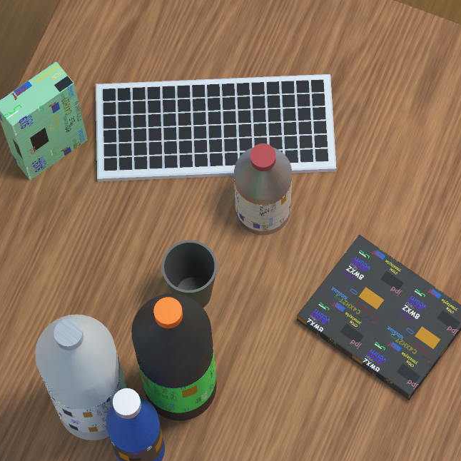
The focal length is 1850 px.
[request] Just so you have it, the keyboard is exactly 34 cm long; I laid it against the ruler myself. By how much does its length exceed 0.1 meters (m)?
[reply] That comes to 0.24 meters.
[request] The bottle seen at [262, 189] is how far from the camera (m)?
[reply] The depth is 2.48 meters.
